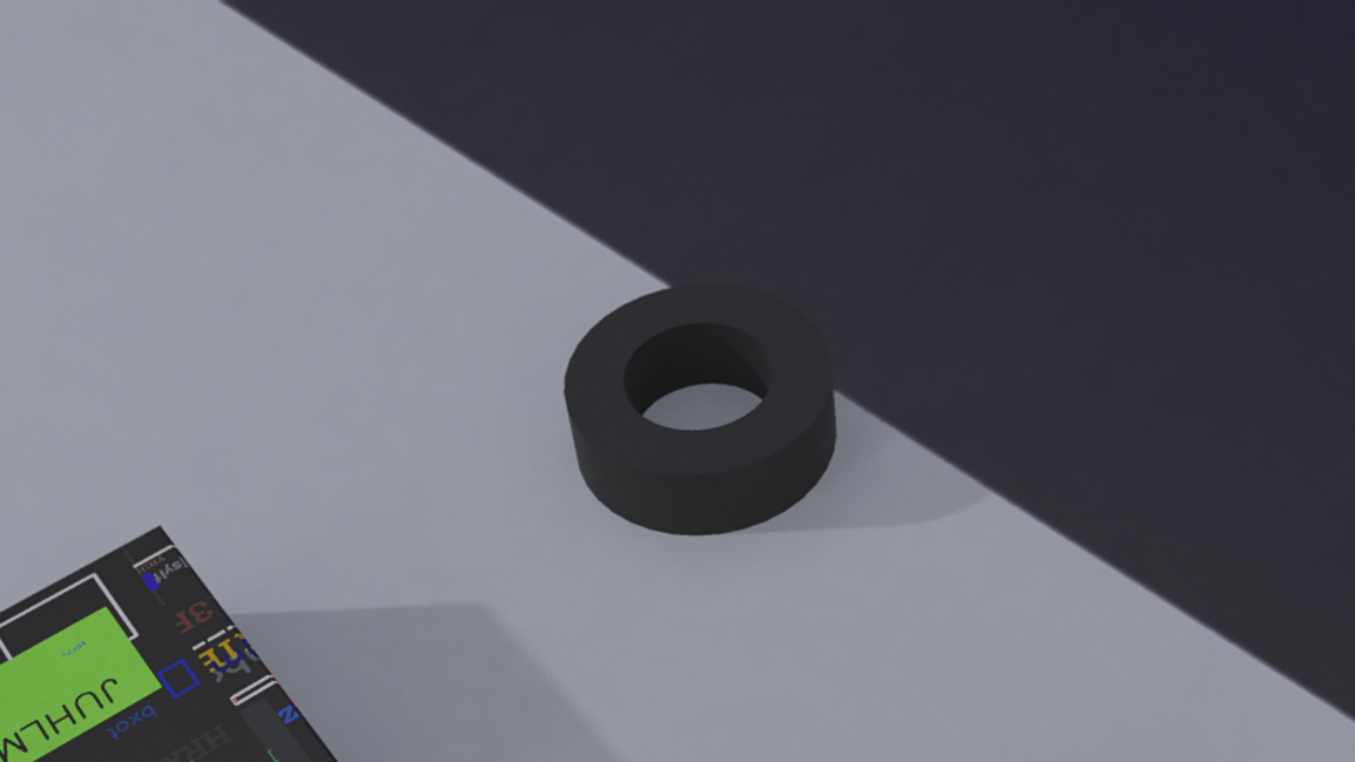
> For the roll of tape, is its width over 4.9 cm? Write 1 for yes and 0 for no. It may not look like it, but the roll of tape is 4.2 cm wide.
0
